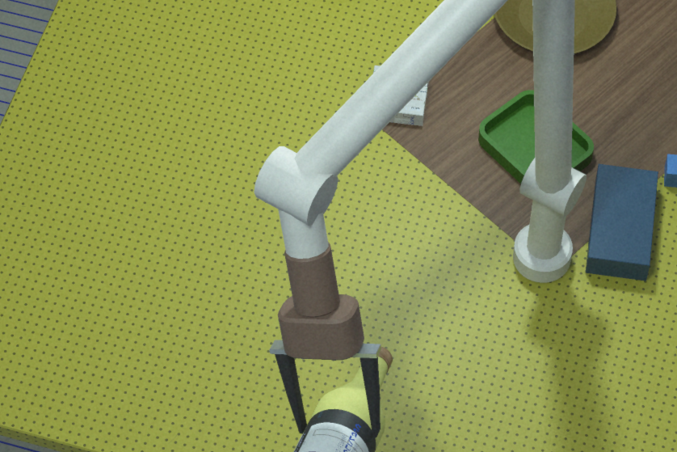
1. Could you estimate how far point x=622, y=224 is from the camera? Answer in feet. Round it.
9
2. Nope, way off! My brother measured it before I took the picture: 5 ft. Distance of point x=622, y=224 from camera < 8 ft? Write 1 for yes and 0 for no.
1
